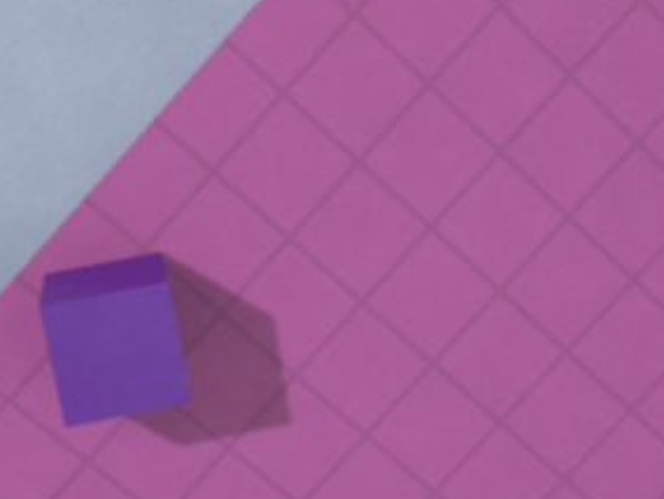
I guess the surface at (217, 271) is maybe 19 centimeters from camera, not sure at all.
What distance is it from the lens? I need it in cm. 23.1 centimeters.
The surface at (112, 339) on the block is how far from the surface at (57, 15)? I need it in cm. 6.1 centimeters.
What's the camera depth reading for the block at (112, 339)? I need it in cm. 20.6 centimeters.
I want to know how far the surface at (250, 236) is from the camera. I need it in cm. 23 centimeters.
